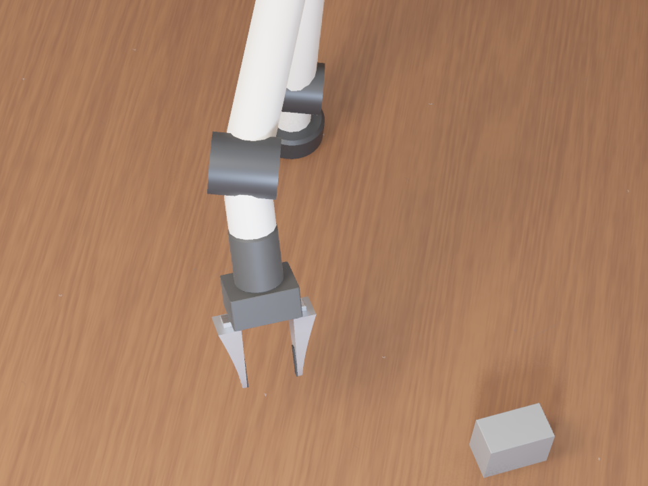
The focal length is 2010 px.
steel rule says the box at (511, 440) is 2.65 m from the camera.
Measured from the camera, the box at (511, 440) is 2.65 m away.
